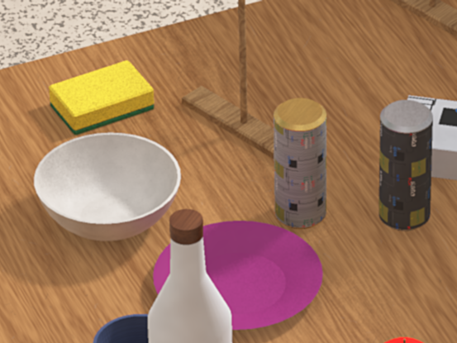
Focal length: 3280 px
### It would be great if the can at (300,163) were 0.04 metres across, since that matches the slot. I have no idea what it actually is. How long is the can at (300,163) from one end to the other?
0.14 metres.

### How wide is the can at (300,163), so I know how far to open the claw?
0.05 metres.

